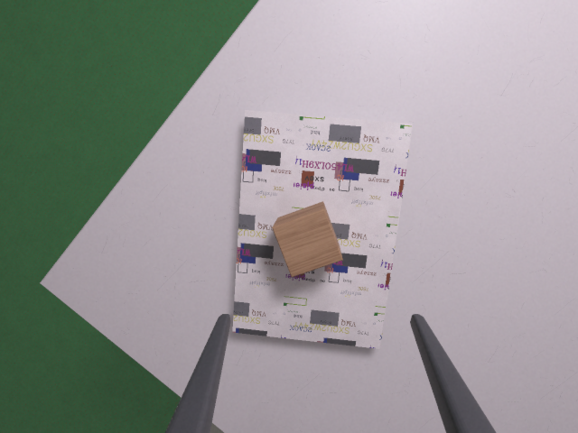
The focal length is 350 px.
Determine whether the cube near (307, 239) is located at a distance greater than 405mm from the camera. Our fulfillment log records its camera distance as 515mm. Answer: Yes
